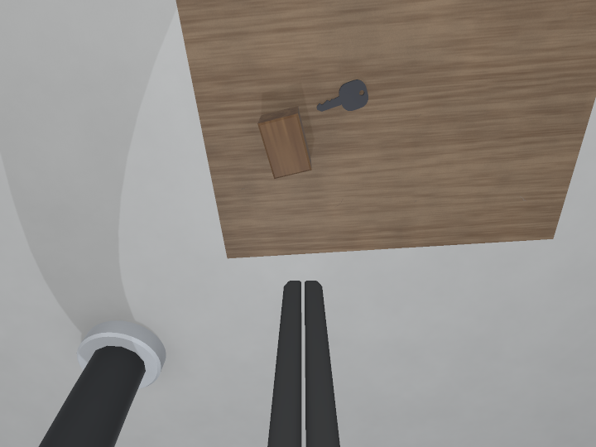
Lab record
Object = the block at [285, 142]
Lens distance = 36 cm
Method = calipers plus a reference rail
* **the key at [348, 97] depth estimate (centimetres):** 37.3
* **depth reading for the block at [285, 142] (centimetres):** 36
